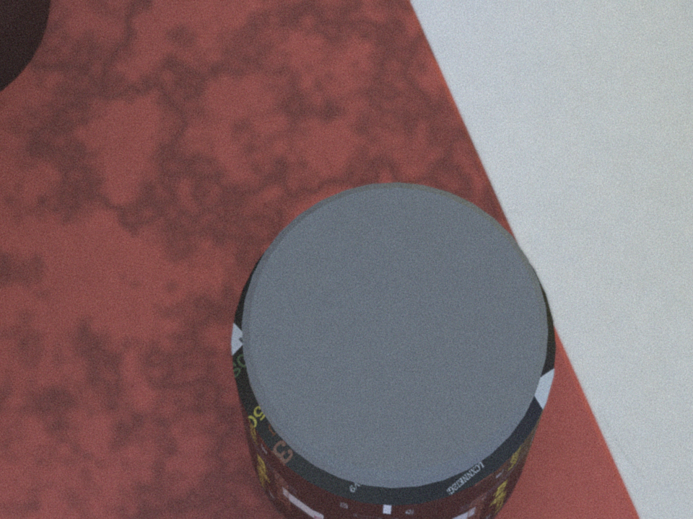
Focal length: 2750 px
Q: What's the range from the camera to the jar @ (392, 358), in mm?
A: 687mm
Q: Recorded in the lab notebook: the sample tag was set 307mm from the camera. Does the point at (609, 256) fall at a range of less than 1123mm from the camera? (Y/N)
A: N
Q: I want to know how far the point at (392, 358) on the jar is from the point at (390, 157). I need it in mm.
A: 162mm
